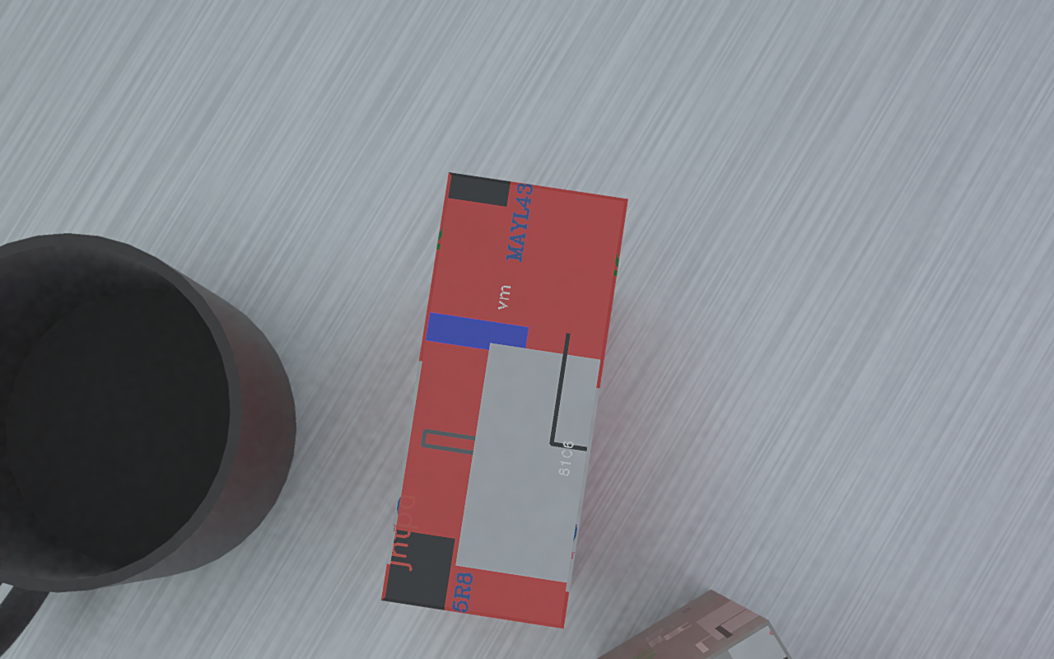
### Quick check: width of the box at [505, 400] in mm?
38 millimetres

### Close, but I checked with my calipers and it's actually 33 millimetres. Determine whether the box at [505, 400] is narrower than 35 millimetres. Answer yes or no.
Yes

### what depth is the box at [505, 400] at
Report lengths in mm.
368 millimetres

